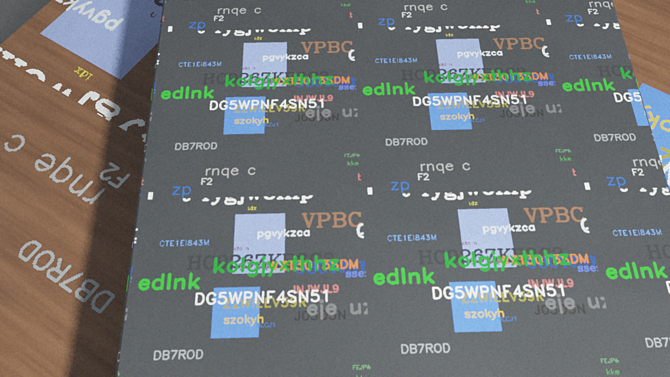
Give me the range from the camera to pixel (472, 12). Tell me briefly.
Roughly 24.5 cm.
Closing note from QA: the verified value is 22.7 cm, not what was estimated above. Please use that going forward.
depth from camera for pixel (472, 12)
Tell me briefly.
22.7 cm, as you mentioned.
